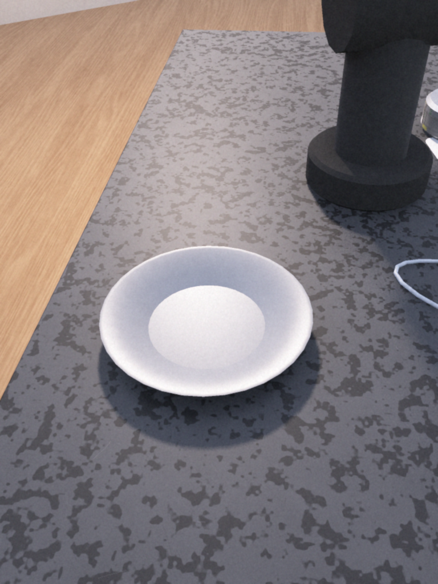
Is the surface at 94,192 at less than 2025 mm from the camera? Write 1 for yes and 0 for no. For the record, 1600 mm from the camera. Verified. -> 1
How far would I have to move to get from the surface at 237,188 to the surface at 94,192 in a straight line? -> 1173 mm
